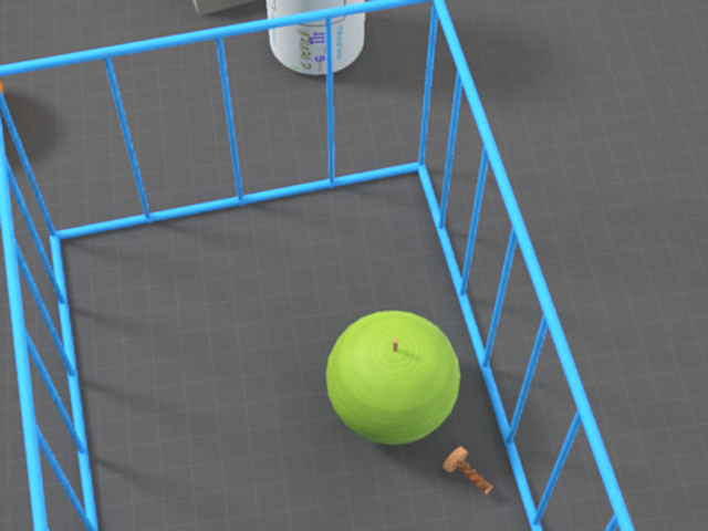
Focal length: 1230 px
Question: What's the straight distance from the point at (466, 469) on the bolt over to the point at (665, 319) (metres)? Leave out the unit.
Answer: 0.151

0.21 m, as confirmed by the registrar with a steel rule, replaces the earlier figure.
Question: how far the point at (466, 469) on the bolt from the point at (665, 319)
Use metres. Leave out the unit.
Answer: 0.21

